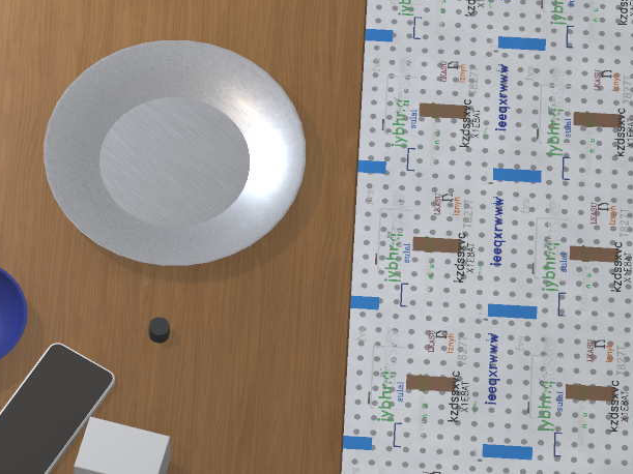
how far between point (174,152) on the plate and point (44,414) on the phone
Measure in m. approximately 0.31 m
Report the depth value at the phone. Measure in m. approximately 4.75 m
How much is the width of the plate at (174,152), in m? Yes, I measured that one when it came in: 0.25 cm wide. That 0.25 cm doesn't fit this picture. I'd estimate 0.25 m.
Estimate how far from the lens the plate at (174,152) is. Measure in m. approximately 4.91 m
